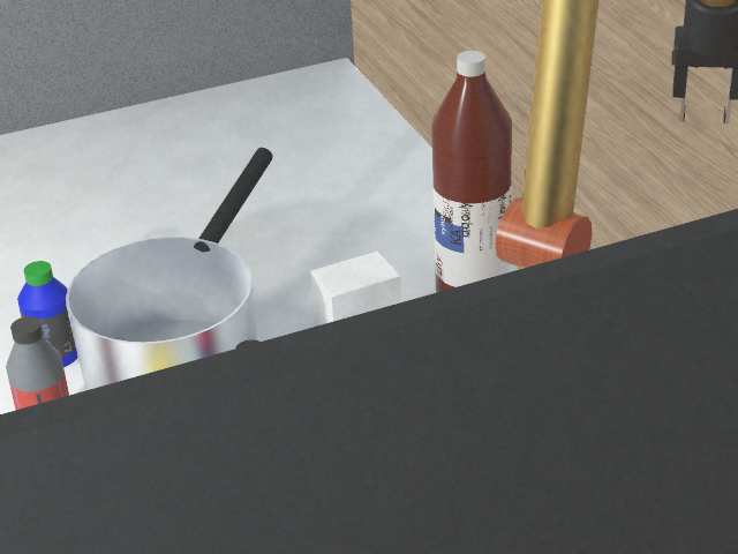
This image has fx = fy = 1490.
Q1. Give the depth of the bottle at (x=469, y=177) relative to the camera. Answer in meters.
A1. I'd estimate 1.62 m.

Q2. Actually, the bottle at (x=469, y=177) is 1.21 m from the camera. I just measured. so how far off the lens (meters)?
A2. According to the information above, 1.21 m.

